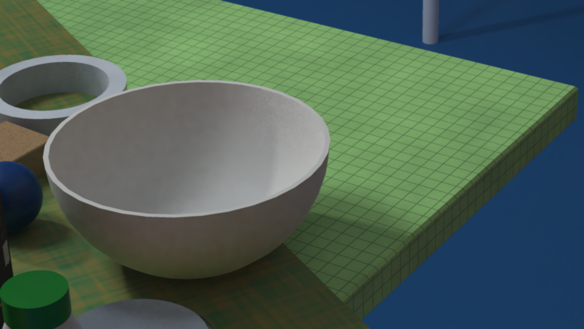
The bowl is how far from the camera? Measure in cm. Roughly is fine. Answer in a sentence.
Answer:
The camera is 92 cm from the bowl.
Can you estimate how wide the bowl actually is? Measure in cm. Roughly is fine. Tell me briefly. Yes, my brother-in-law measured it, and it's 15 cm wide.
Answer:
15 cm
